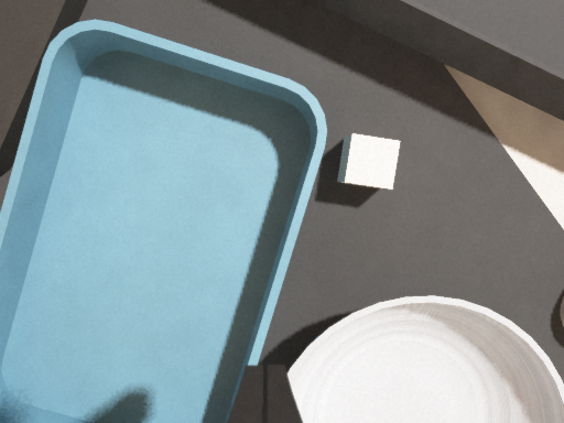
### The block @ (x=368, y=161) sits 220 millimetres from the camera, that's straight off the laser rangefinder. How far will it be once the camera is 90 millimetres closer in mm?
Going by the figure you gave, it's 130 millimetres.

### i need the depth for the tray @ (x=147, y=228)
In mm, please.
The distance between the lens and the tray @ (x=147, y=228) is 238 millimetres.

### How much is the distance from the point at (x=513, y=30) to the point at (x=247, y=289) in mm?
The straight-line distance between the point at (x=513, y=30) and the point at (x=247, y=289) is 190 millimetres.

